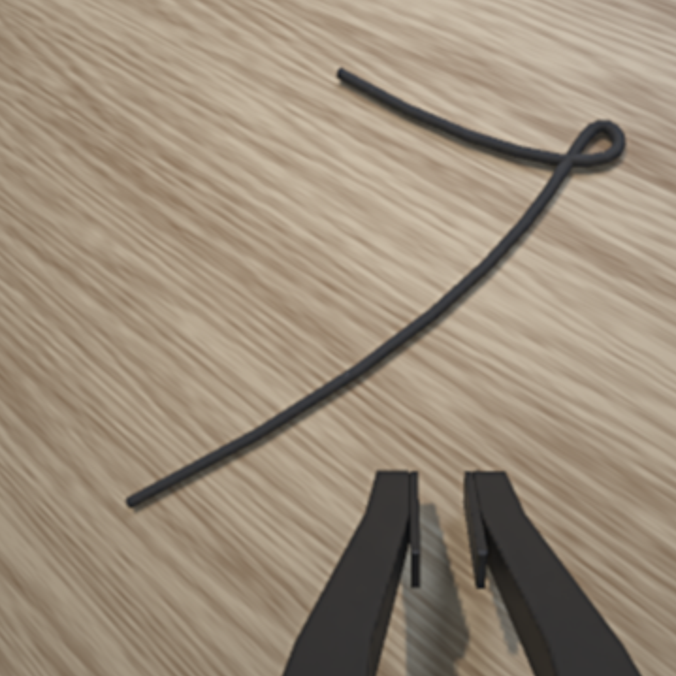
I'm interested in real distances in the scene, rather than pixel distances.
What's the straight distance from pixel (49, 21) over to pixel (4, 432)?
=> 18.5 cm
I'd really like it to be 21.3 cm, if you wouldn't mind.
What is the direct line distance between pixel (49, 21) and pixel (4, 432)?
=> 18.5 cm
